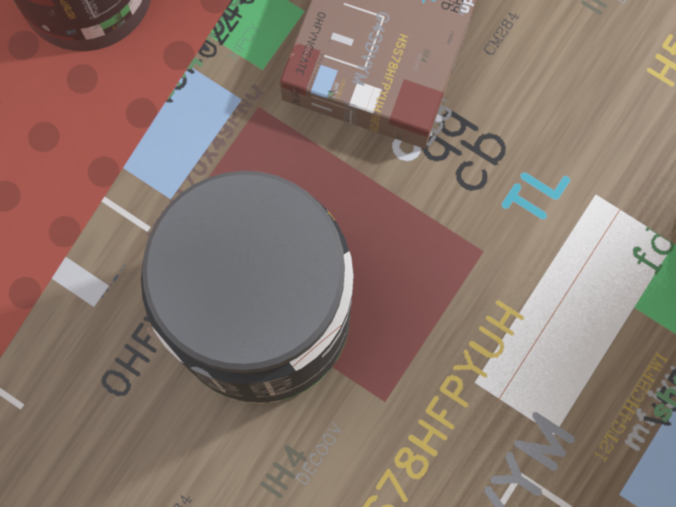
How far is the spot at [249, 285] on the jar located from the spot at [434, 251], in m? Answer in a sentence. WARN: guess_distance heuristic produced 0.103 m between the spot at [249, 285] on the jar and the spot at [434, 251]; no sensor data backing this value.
A straight line from the spot at [249, 285] on the jar to the spot at [434, 251] would be 0.145 m long.
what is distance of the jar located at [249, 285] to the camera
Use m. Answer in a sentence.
The camera depth at the jar located at [249, 285] is 0.463 m.
